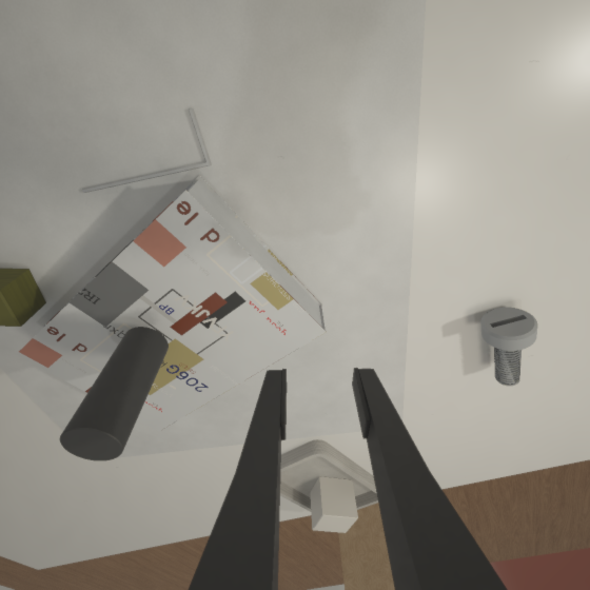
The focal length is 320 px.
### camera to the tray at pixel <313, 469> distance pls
Looks like 410 millimetres.

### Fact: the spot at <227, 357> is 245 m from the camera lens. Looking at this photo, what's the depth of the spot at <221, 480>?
That's 428 millimetres.

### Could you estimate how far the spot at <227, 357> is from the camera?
245 m can't be right. It looks like about 245 millimetres.

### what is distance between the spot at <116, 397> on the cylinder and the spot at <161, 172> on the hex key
Somewhere around 137 millimetres.

